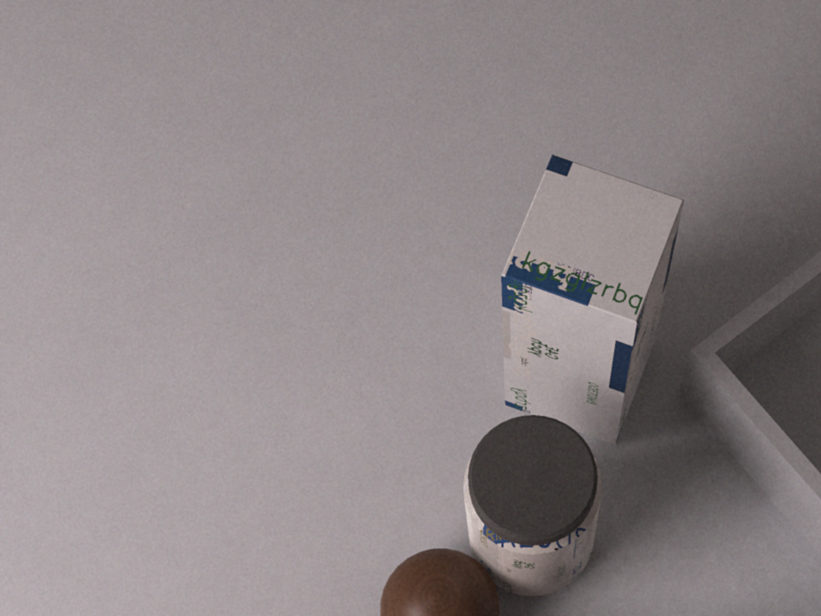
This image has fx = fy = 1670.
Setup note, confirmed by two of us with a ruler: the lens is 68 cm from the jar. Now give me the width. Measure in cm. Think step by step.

Depth = 68.0 cm (from the question)
Opposite edges: (465, 505), (599, 505)
Size in pixels = 599 − 465 = 134 px
Physical size = depth × size in pixels ÷ focal length = 68.0 × 134 ÷ 1670 = 5.5 cm
